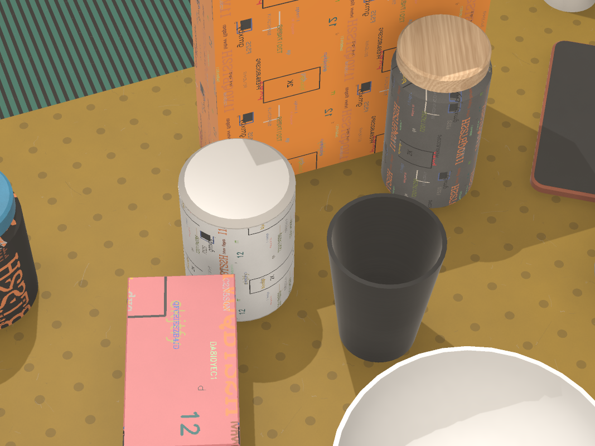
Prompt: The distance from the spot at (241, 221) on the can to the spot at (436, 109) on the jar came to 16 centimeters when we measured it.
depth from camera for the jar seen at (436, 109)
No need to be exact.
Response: That's 92 centimeters.

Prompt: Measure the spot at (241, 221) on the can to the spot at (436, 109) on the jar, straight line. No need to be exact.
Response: 16 centimeters

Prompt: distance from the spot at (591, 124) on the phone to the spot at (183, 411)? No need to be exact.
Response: I get 42 centimeters.

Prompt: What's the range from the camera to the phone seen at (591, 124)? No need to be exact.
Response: Depth: 105 centimeters.

